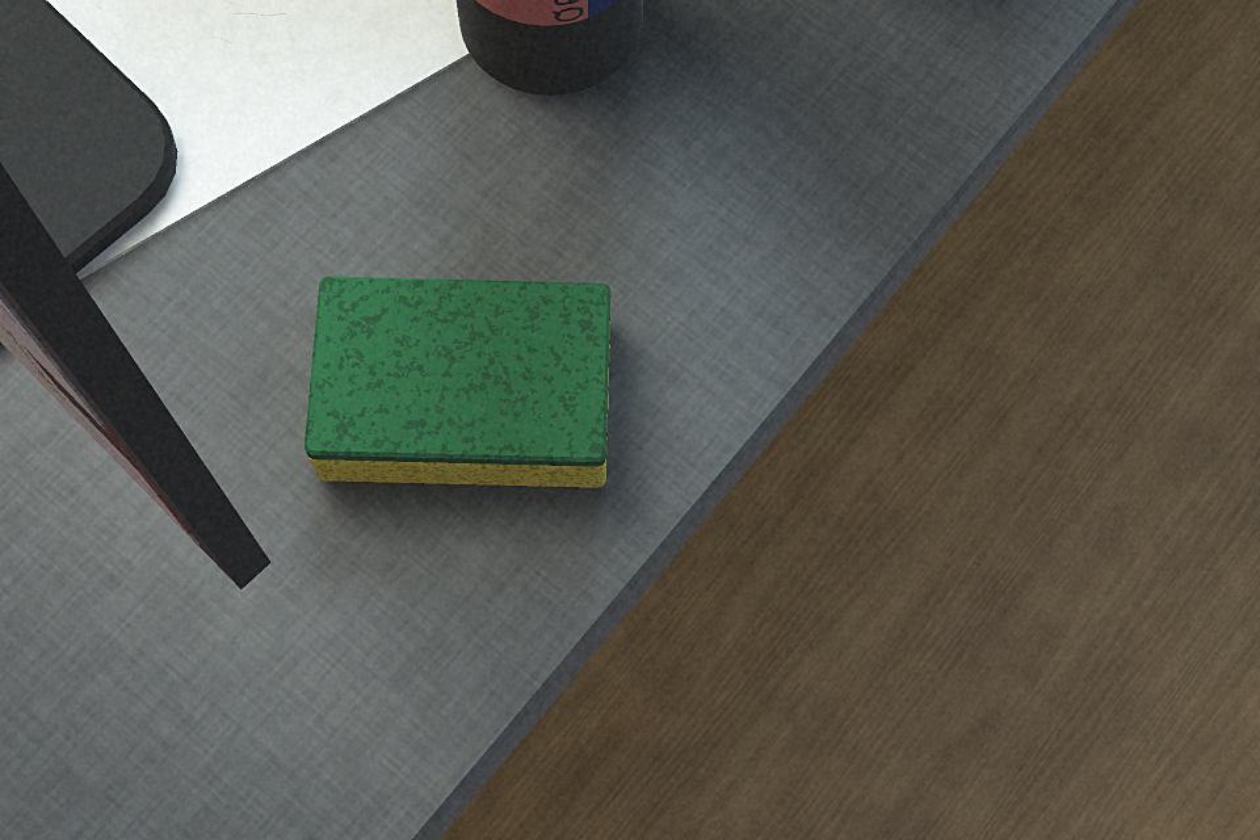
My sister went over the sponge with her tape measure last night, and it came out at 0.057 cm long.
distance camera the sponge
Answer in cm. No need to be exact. 49 cm.
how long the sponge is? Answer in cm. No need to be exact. 0.057 cm can't be right. It looks like about 9 cm.
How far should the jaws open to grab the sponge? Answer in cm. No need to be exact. 6 cm.
